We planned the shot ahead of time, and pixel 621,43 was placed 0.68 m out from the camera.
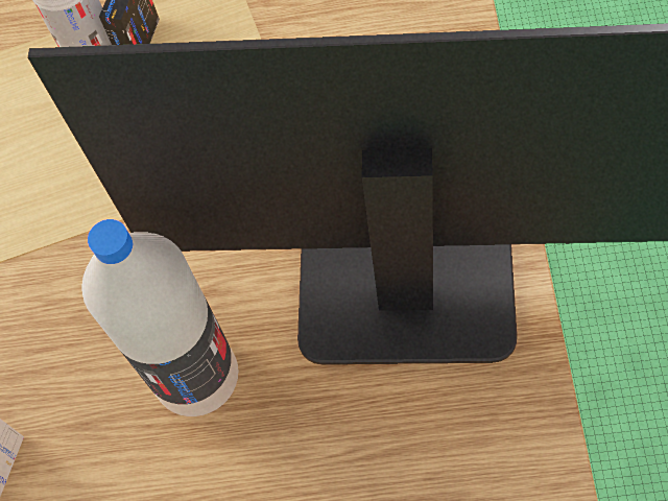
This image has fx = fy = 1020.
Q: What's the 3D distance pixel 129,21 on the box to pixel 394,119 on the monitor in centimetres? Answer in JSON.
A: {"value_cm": 50}
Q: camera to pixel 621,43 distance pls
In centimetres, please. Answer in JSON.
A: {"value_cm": 68}
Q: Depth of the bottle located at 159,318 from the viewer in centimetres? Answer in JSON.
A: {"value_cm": 80.6}
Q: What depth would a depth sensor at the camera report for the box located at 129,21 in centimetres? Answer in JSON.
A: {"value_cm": 115.4}
